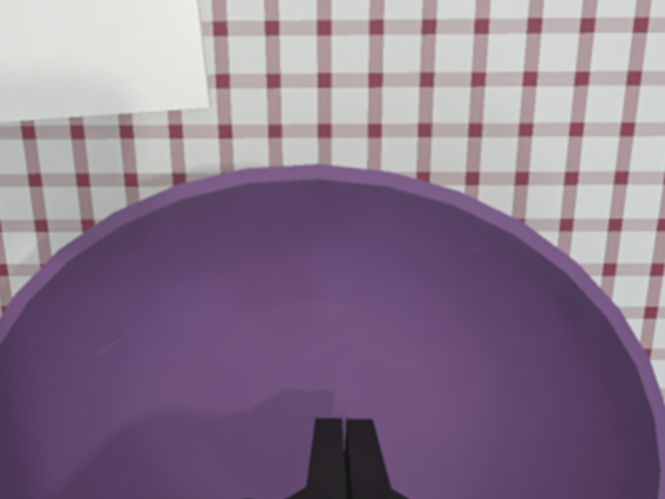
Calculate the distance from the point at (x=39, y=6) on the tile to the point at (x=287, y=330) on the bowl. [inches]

That's roughly 4 inches.

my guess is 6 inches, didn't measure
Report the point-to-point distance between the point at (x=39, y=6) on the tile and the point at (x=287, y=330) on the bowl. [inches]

I get 4 inches.

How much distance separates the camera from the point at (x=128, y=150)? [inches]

Somewhere near 7 inches.

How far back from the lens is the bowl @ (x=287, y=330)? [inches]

That's 8 inches.

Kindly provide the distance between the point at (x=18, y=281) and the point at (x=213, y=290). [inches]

They're about 2 inches apart.

